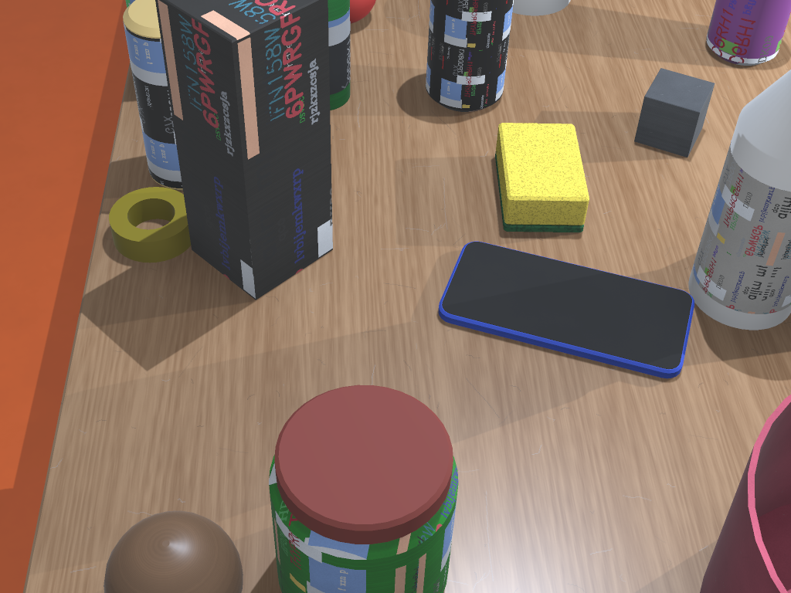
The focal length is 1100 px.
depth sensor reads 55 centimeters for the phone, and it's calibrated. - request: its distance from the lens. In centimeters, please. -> 55 centimeters
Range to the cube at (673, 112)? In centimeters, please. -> 63.2 centimeters
